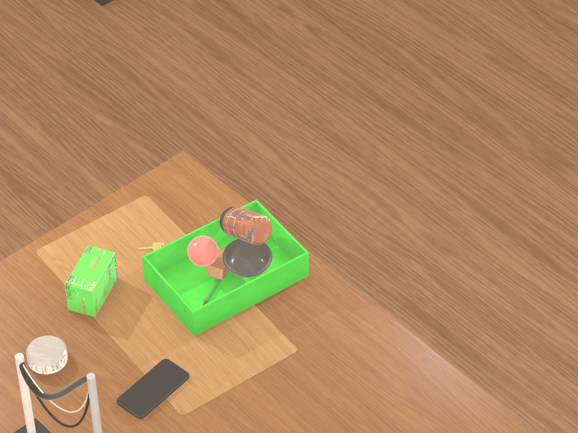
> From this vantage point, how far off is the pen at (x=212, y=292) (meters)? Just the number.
4.23
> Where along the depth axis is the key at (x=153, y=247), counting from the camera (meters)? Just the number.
4.33
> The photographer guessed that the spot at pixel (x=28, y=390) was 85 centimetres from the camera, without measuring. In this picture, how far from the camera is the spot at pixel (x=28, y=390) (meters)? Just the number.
3.85
